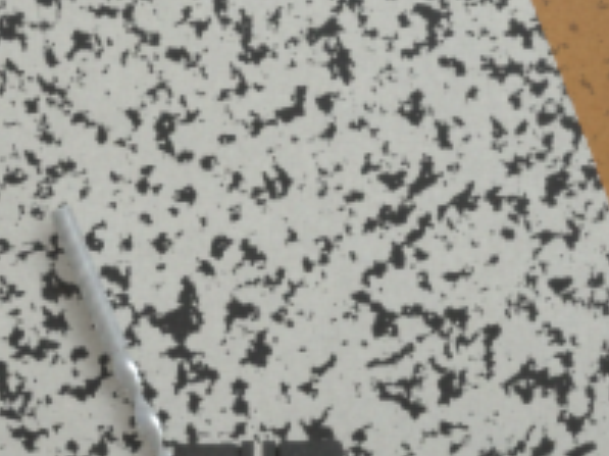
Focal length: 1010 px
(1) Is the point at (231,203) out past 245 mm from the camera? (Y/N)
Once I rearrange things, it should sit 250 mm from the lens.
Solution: N
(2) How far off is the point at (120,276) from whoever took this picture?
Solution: 181 mm
